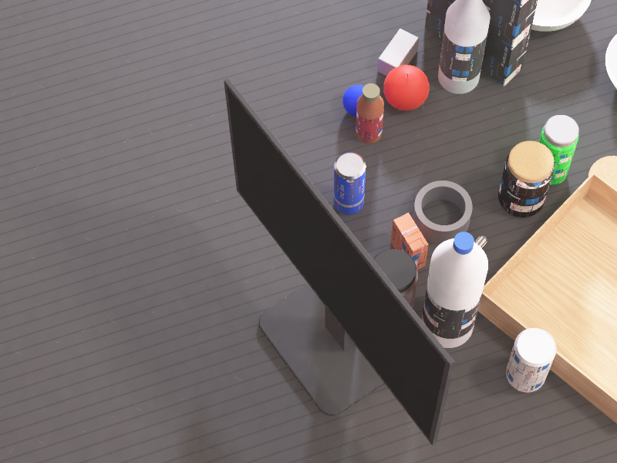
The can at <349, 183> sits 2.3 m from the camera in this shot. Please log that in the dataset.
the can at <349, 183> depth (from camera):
2.3 m
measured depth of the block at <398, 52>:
2.51 m
